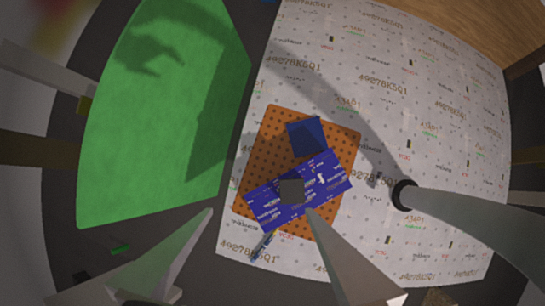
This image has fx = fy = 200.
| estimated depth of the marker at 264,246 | 47.3 centimetres. |
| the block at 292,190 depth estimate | 36 centimetres. |
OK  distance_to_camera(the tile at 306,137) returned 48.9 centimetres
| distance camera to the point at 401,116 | 46.8 centimetres. |
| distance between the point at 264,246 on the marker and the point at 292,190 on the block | 21.4 centimetres. |
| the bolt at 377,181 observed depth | 44.5 centimetres. |
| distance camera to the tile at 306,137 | 48.9 centimetres. |
